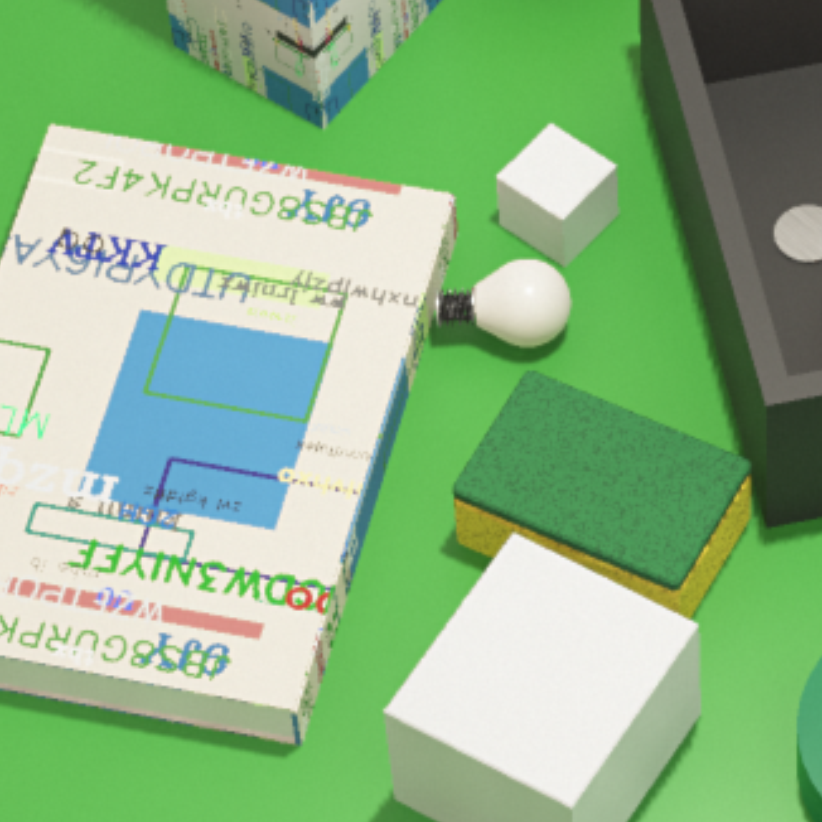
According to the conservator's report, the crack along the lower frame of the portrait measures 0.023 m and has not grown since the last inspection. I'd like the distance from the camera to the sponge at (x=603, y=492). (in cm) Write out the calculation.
Actual size ≈ 9.2 cm
Edge pixels: (477, 449), (726, 552)
Size in the image = √((726 − 477)² + (552 − 449)²) = 269 px
Focal length ≈ 5070 px
Distance = focal length × actual size ÷ size in the image = 5070 × 9.2 ÷ 269 = 173.4 cm
